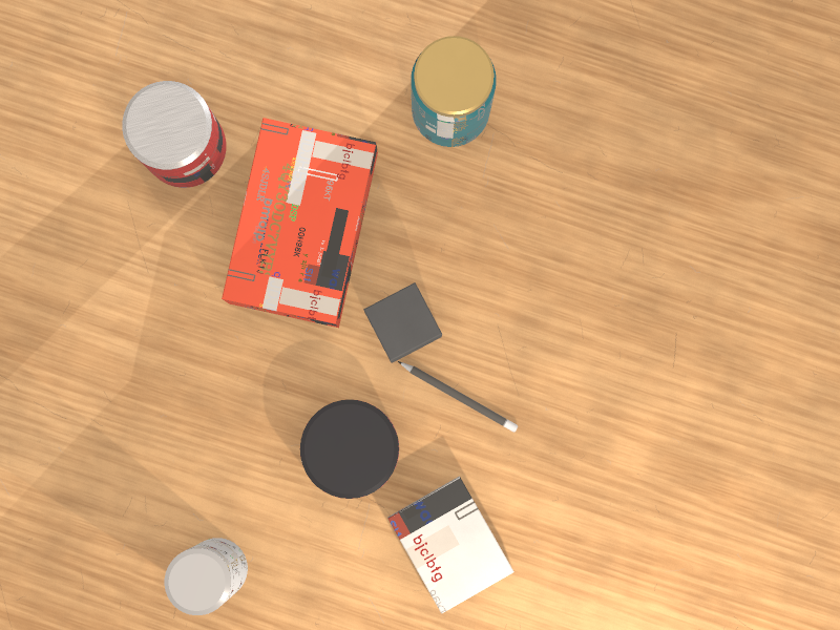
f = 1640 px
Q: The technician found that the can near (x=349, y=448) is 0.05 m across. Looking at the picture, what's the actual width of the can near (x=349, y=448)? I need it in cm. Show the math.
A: Physical span ≈ 5.0 cm (your figure)
No estimate is needed, so the answer is 5.0 cm.
